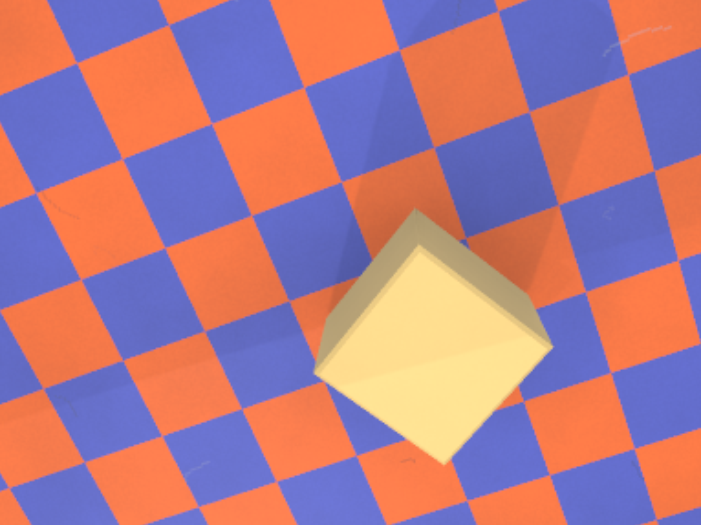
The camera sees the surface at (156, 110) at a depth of 19.1 cm.
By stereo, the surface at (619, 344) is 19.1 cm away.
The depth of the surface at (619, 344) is 19.1 cm.
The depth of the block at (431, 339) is 15.7 cm.
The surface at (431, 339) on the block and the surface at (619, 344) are 5.9 cm apart.
